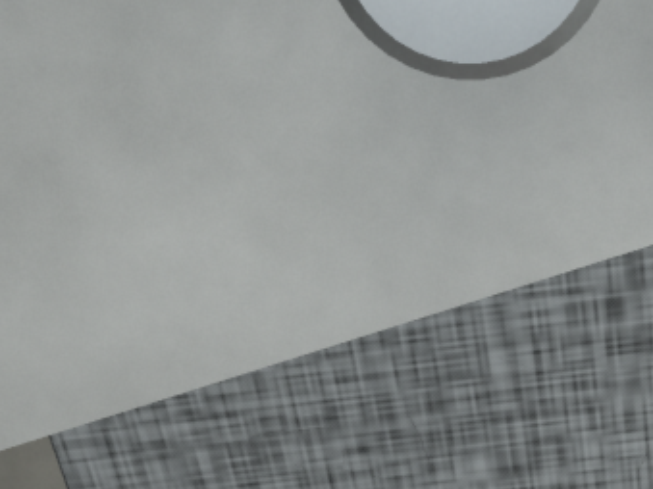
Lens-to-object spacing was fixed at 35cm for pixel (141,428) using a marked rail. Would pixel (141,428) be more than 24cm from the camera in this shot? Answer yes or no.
yes
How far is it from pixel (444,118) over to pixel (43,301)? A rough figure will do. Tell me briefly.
Straight line: 13cm.
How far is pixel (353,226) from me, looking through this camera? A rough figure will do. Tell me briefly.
31cm from the camera.
